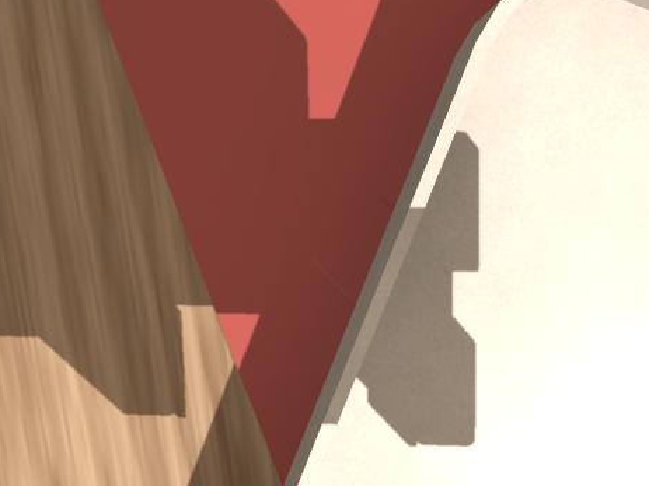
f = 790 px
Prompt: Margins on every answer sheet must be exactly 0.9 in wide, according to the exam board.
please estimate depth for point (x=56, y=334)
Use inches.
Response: 6.2 in

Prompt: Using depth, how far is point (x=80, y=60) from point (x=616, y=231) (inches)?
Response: 4.2 in

